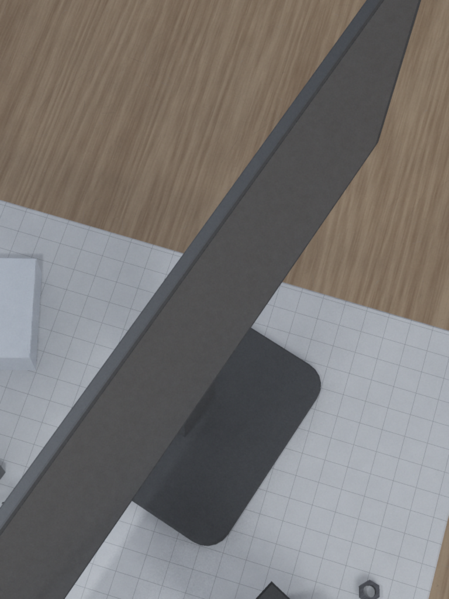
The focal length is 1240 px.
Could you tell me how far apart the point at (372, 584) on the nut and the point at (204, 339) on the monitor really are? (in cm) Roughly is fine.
38 centimetres.

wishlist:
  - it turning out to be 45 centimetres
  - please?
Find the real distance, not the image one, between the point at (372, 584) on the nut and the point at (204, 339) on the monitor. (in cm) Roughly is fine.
38 centimetres.

